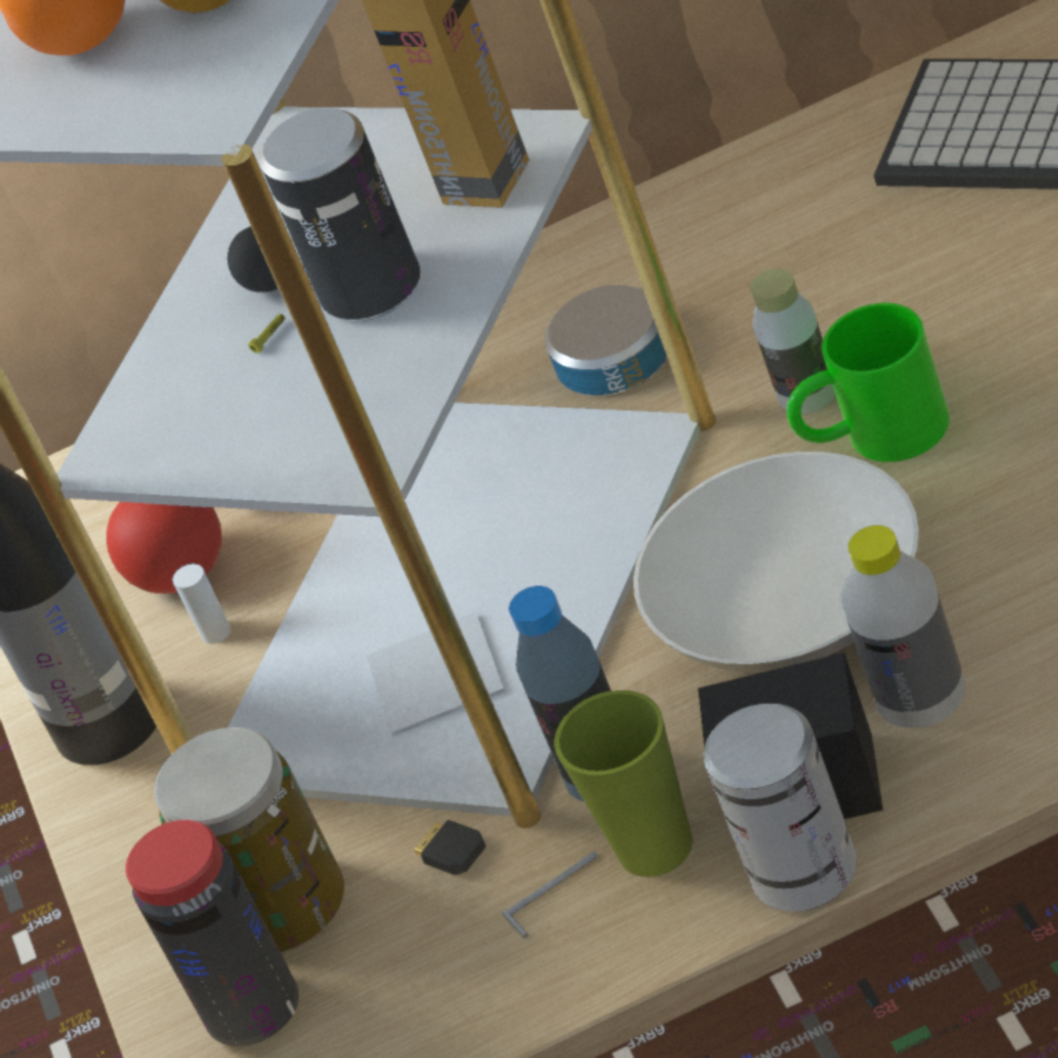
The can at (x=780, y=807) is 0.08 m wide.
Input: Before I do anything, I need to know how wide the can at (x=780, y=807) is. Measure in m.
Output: 0.08 m
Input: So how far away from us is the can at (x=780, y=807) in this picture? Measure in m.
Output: 2.82 m
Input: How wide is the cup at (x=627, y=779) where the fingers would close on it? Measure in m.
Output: 0.07 m
